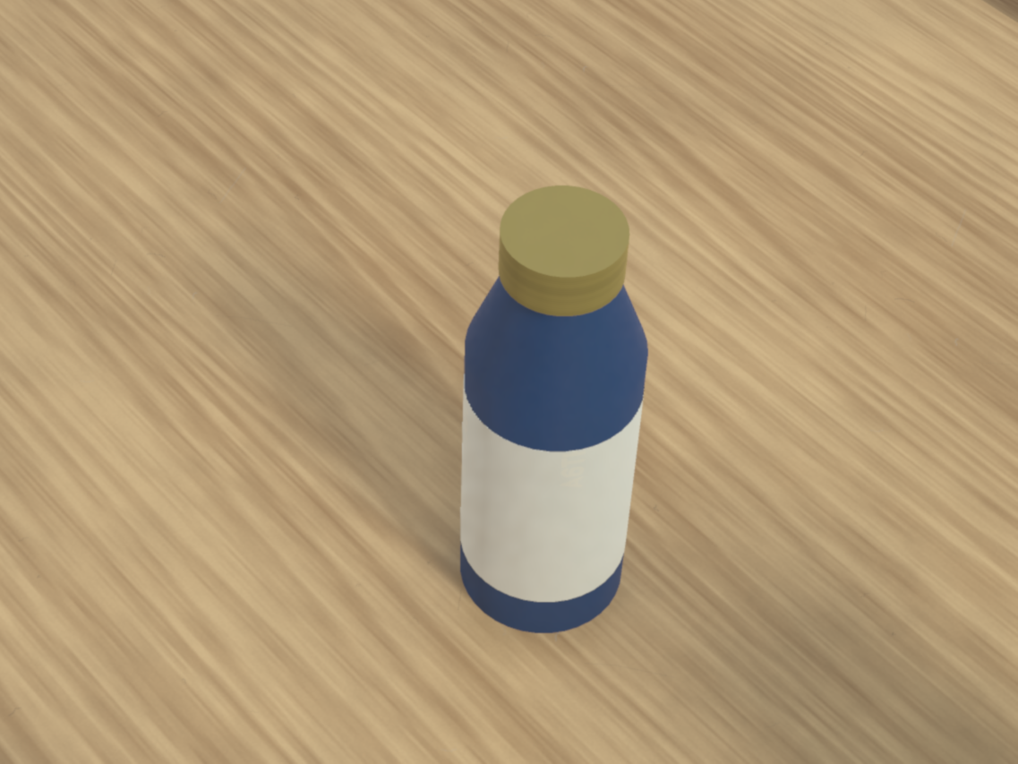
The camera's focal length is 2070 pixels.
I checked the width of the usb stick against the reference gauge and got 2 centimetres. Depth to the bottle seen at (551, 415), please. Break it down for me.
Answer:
Physical span ≈ 4.4 cm
Edge pixels: (463, 406), (641, 412)
Span in pixels = √((641 - 463)² + (412 - 406)²) = 178 px
Distance = focal length · physical span / span in pixels = 2070 · 4.4 / 178 = 51.2 cm
